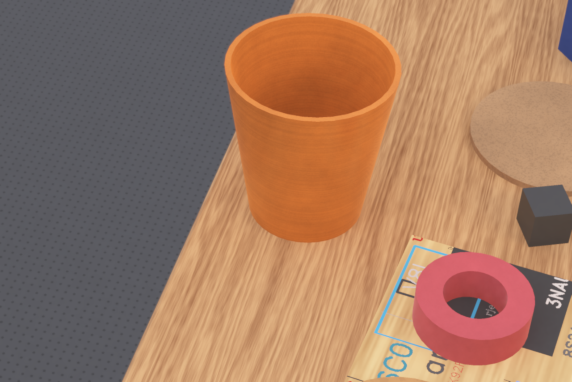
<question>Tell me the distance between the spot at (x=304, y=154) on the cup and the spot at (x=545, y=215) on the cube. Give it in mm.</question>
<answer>I'd say 137 mm.</answer>
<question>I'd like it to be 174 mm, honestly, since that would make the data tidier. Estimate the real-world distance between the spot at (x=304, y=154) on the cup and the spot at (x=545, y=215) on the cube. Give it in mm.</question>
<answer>It comes to 137 mm.</answer>
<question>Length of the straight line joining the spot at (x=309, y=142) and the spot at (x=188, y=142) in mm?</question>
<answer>That's roughly 1536 mm.</answer>
